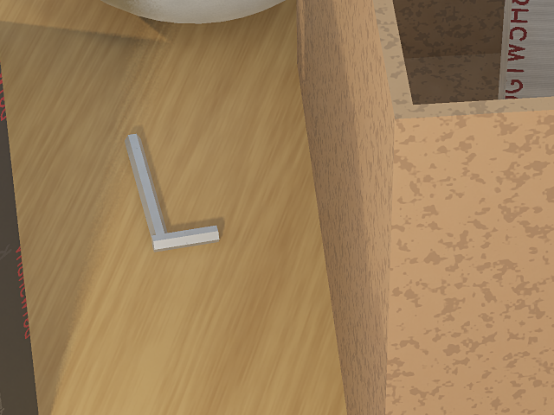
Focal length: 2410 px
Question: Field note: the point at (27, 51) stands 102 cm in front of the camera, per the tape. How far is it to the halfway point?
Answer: 51 cm.

